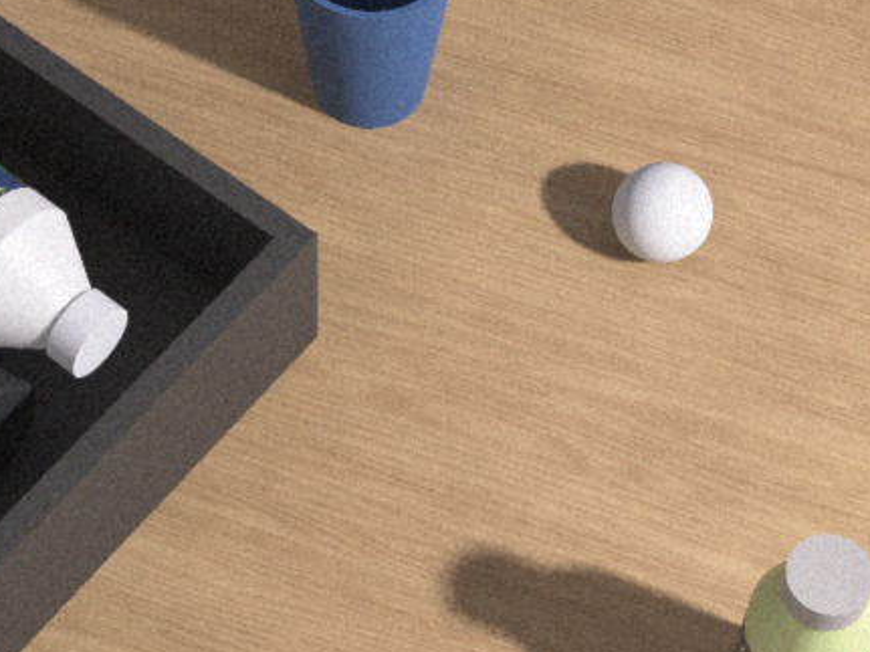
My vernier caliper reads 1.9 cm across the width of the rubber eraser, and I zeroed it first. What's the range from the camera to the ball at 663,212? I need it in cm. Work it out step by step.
Physical size ≈ 3.9 cm
Opposite edges: (612, 211), (711, 211)
Size in the image = 711 − 612 = 99 px
Focal length ≈ 2730 px
Depth = focal length × physical size ÷ size in the image = 2730 × 3.9 ÷ 99 = 107.5 cm
